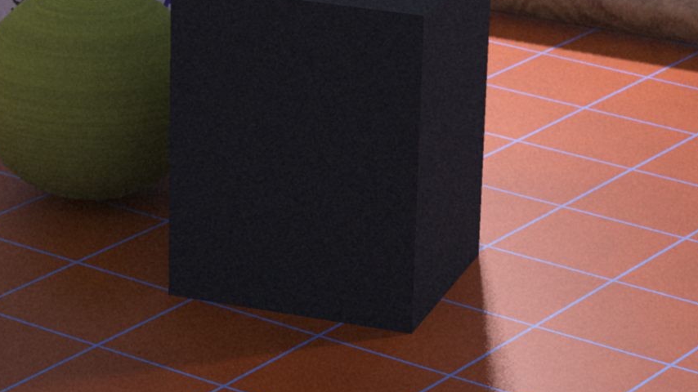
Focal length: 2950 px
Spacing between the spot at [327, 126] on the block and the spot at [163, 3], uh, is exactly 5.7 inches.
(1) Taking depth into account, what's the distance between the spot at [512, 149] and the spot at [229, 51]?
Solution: 6.7 inches
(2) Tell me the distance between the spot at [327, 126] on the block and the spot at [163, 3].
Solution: 5.7 inches
